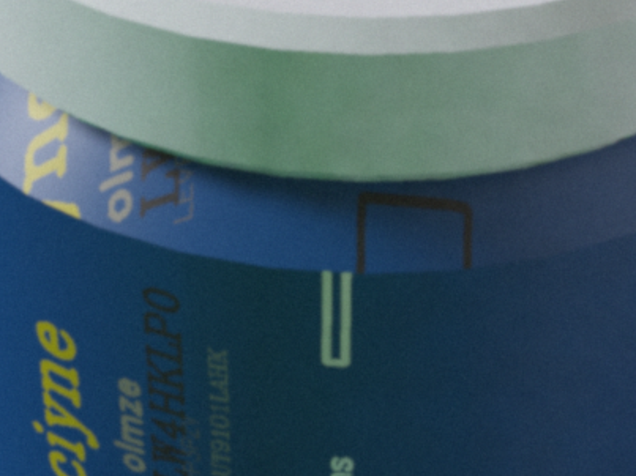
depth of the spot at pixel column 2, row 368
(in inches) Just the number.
7.9

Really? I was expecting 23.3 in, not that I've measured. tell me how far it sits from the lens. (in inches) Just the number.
7.9

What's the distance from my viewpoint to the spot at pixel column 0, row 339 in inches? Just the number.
7.8

